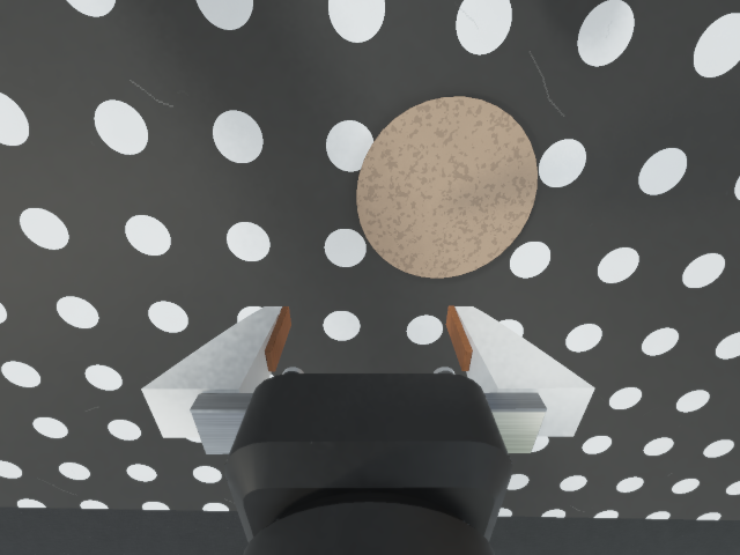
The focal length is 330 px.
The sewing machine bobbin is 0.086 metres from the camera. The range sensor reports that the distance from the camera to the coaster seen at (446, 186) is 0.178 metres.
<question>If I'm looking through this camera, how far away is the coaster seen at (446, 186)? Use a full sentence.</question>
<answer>The camera sees the coaster seen at (446, 186) at a depth of 0.178 metres.</answer>
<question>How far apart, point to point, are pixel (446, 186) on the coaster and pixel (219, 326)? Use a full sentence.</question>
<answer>The vector from pixel (446, 186) on the coaster to pixel (219, 326) has a length of 0.171 metres.</answer>
